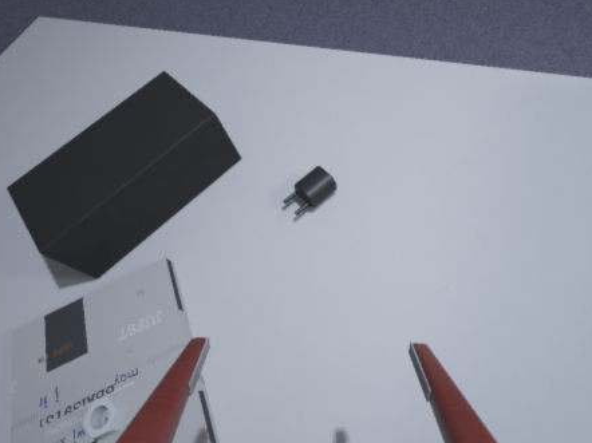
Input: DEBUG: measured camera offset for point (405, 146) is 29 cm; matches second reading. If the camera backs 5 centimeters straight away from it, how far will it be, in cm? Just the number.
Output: 34
